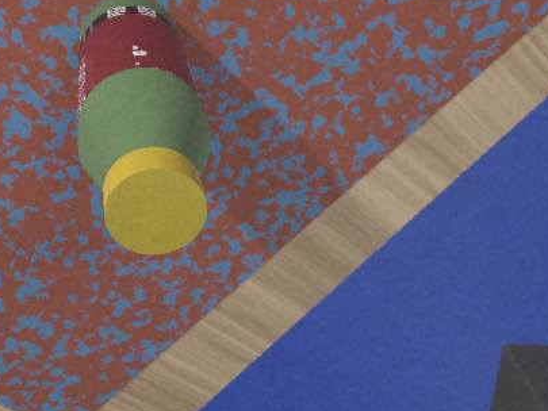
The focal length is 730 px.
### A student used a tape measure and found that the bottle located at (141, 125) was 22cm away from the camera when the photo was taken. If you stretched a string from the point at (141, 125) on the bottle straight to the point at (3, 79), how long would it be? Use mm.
It comes to 129 millimeters.

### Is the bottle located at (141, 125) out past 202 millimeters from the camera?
yes

